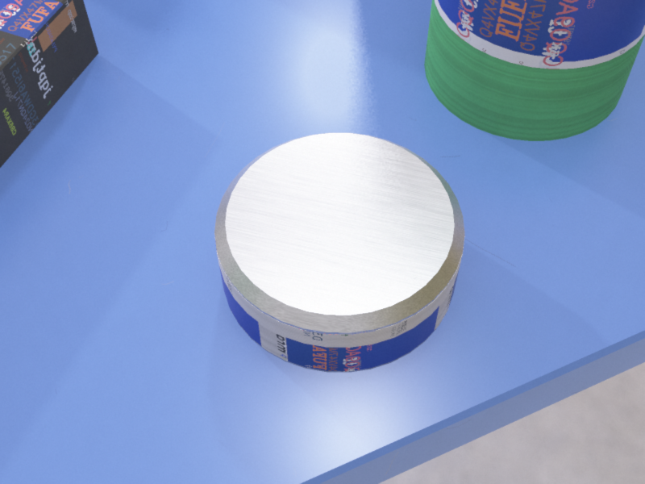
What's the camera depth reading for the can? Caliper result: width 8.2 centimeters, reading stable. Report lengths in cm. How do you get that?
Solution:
Physical span ≈ 8.2 cm (as stated)
Edge pixels: (215, 235), (458, 268)
Span in pixels = sqrt((458 - 215)^2 + (268 - 235)^2) = 245 px
Focal length ≈ 830 px
Distance from the camera = focal length * physical span / span in pixels = 830 * 8.2 / 245 = 27.8 cm
